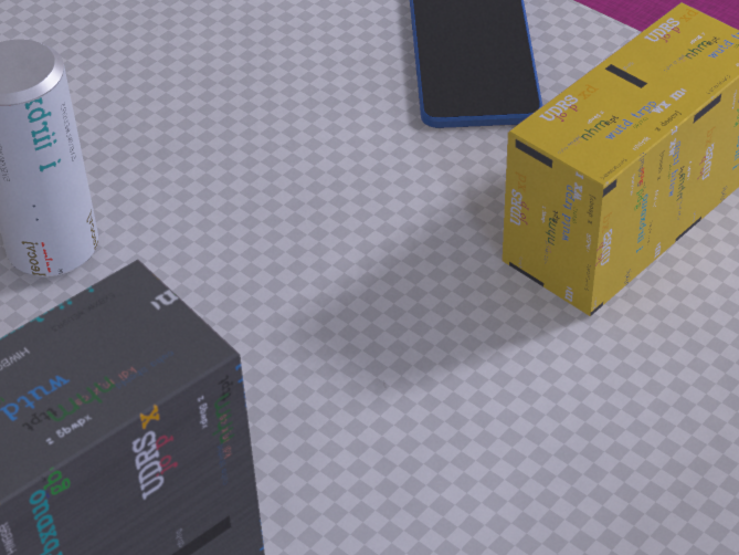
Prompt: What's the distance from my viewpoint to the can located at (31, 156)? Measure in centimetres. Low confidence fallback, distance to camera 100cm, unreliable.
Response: Approximately 84.3cm

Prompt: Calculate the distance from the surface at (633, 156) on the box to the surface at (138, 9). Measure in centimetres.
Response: Approximately 41.1cm

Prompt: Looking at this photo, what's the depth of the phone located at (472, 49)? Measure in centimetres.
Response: Approximately 103.4cm

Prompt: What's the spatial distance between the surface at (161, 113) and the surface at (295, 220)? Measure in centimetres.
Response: Approximately 13.3cm

